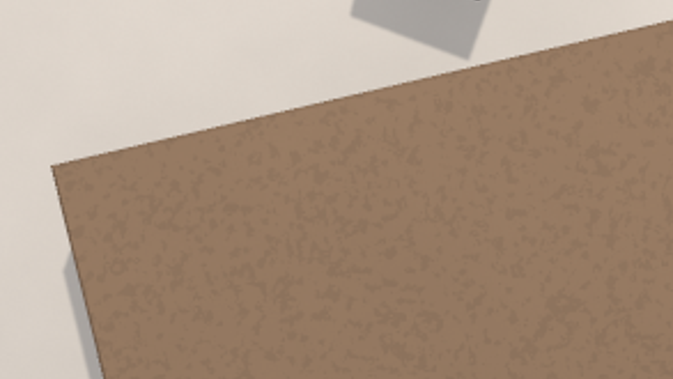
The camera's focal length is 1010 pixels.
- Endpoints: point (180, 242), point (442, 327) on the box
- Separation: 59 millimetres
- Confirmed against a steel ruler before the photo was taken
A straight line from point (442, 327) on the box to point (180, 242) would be 59 millimetres long.
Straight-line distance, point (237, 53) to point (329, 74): 24 millimetres.
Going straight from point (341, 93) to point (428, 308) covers 72 millimetres.
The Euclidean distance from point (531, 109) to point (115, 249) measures 94 millimetres.
